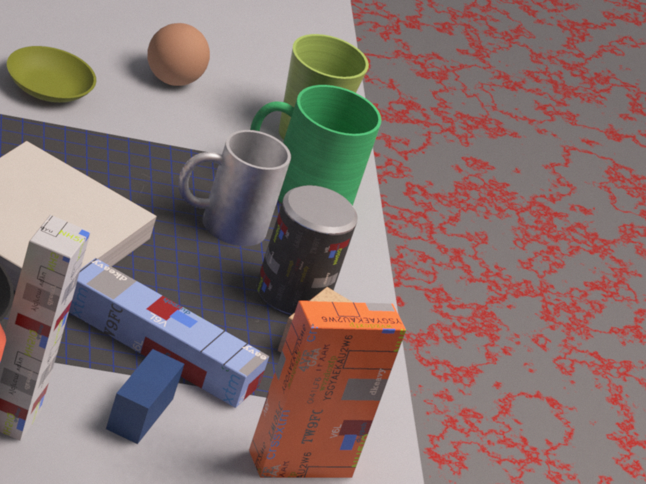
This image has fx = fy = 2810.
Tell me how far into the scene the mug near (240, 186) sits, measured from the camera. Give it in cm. 275
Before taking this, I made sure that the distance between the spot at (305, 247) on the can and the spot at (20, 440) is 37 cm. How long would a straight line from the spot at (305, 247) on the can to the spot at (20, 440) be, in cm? 37
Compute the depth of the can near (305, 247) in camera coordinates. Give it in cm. 269
